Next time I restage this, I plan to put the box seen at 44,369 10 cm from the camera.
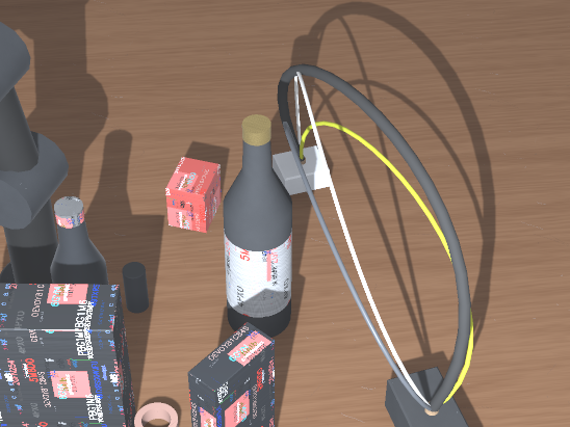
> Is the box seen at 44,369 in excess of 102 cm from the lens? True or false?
True
